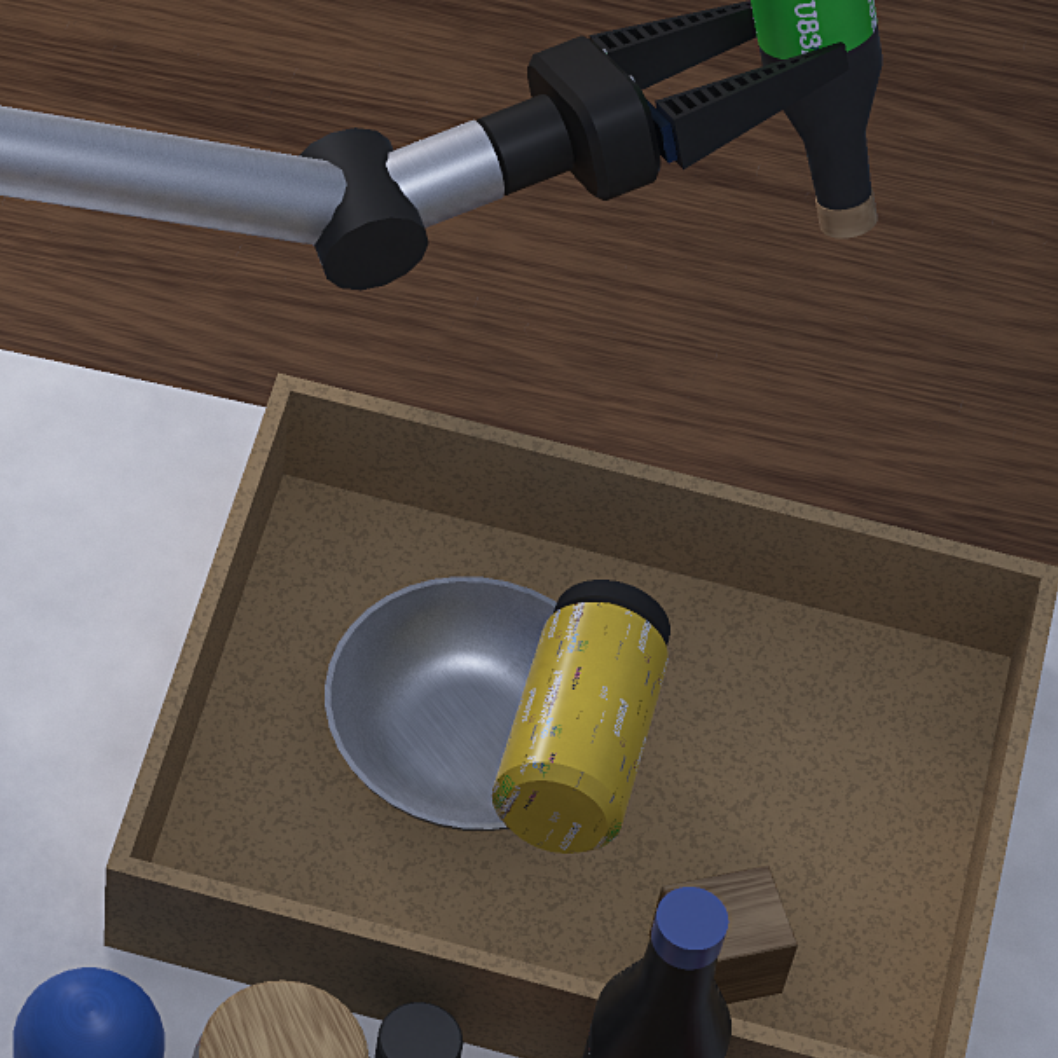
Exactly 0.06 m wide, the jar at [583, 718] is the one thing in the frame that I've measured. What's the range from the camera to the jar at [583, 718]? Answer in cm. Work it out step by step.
Physical size ≈ 6.0 cm, as given
Edge pixels: (520, 698), (646, 734)
Size in pixels = √((646 − 520)² + (734 − 698)²) = 131 px
Focal length ≈ 3850 px
Distance from the camera = focal length × physical size / size in pixels = 3850 × 6.0 / 131 = 176.3 cm
